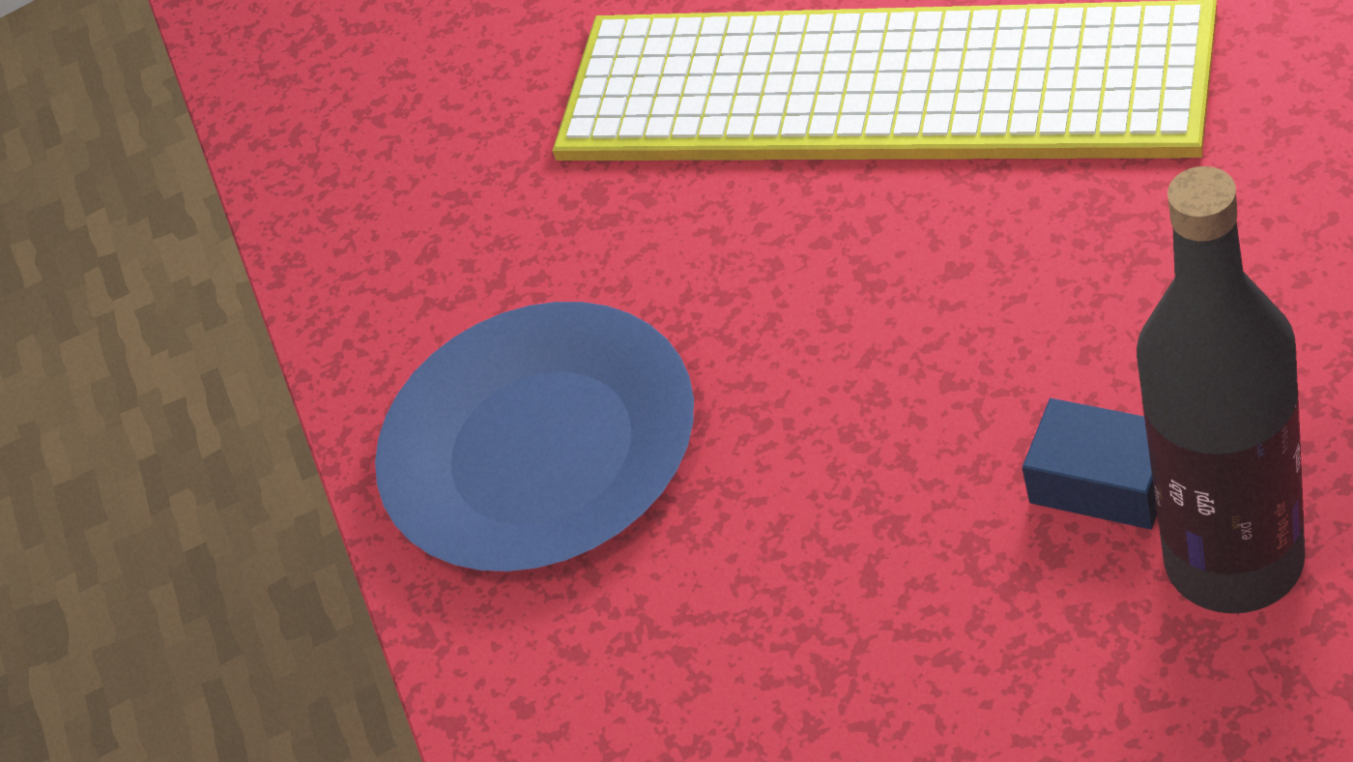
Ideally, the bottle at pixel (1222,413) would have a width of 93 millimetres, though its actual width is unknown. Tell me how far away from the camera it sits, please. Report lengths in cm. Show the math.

Physical span: about 7.4 cm
Opposite edges: (1141, 395), (1297, 384)
Span in pixels = sqrt((1297 - 1141)^2 + (395 - 384)^2) = 156 px
Focal length: about 2280 px
Distance = focal length * physical span / span in pixels = 2280 * 7.4 / 156 = 108.2 cm
